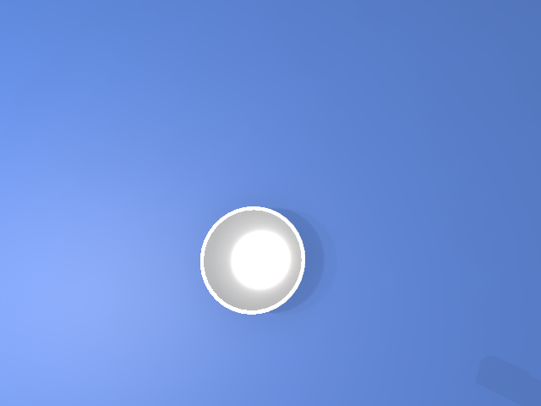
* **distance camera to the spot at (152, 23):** 48.6 centimeters
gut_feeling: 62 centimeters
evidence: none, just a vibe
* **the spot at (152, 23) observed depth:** 48.6 centimeters
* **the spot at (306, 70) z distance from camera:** 44.7 centimeters
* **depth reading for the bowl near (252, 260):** 41.7 centimeters
